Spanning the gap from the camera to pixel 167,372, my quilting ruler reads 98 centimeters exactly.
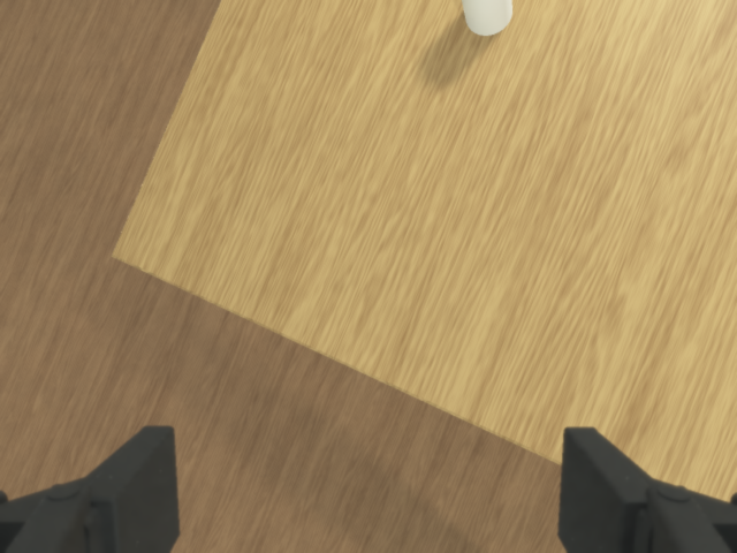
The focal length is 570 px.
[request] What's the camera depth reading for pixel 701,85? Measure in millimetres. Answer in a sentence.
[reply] The camera is 253 mm from pixel 701,85.
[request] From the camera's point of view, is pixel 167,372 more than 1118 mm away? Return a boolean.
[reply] False
